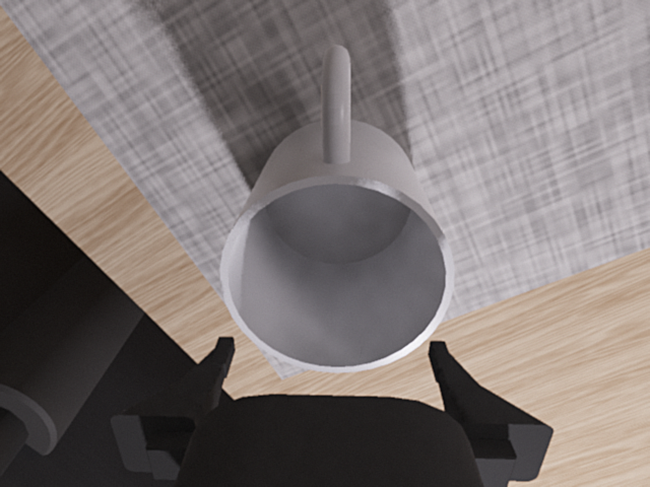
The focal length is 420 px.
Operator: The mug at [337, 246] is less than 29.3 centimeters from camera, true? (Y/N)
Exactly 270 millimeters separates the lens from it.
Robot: Y.
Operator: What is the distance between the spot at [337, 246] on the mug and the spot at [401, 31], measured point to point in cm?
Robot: 12.6 centimeters.
